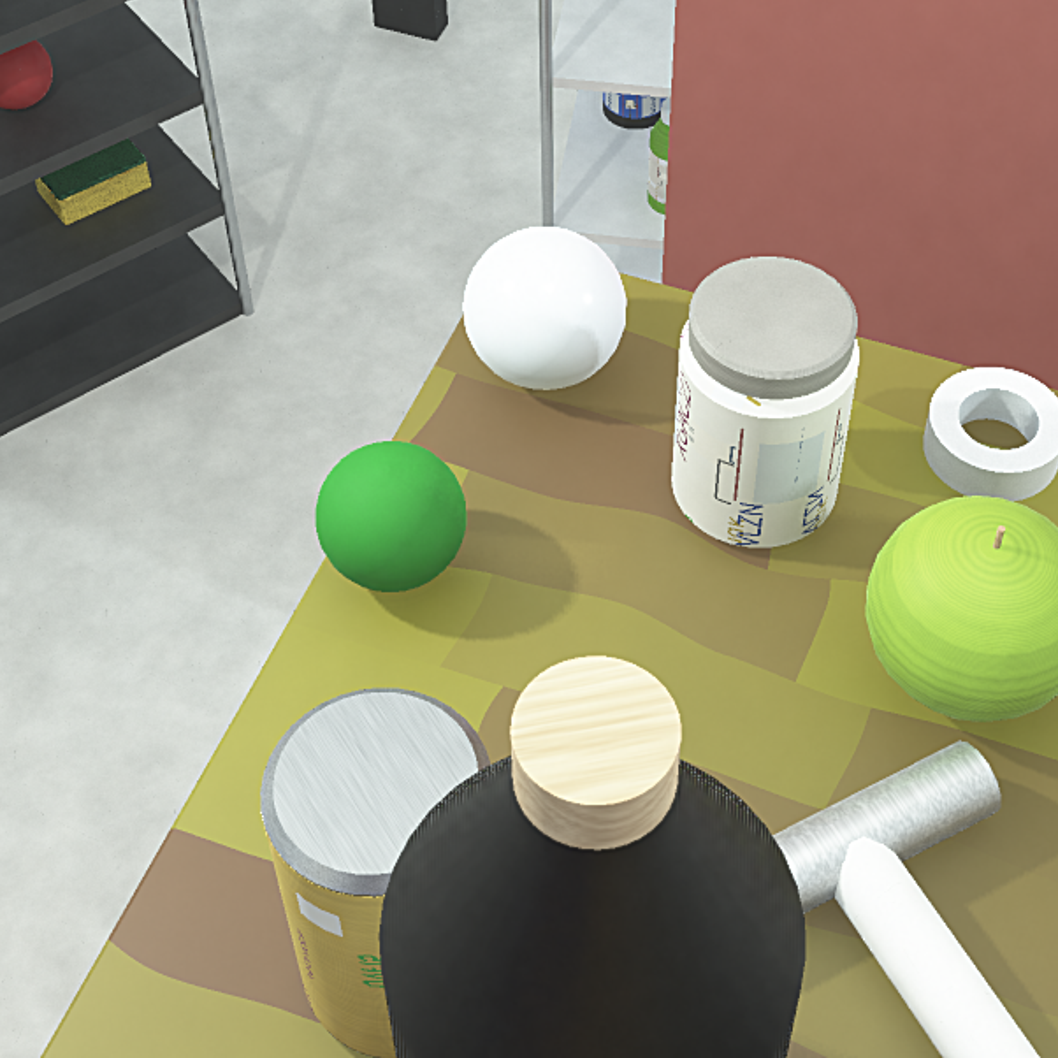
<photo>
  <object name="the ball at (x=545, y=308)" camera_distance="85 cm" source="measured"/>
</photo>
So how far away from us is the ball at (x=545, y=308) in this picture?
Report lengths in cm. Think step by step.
Distance from the camera = 85.0 cm (given)
Answer: 85.0 cm
